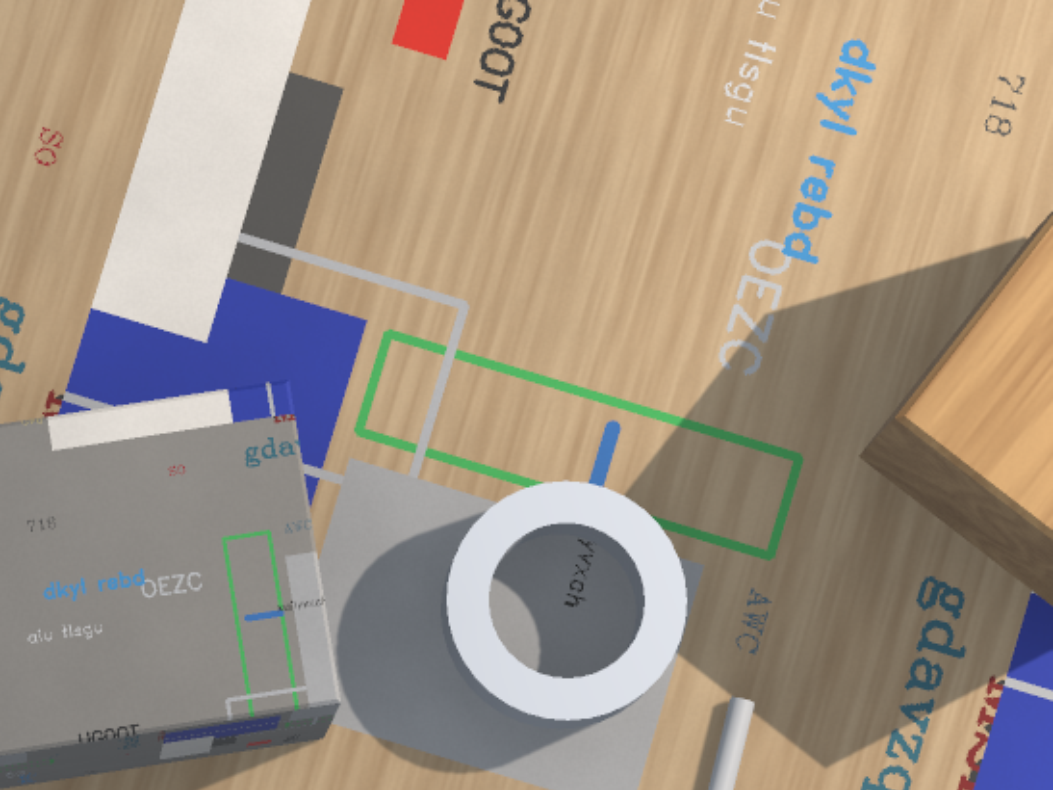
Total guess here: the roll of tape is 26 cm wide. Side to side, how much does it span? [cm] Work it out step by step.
Distance from the camera ≈ 136.4 cm
Opposite edges: (475, 692), (651, 516)
Span in pixels = √((651 - 475)² + (692 - 516)²) = 249 px
Focal length ≈ 6660 px
True span = distance from the camera × span in pixels / focal length = 136.4 × 249 / 6660 = 5.1 cm
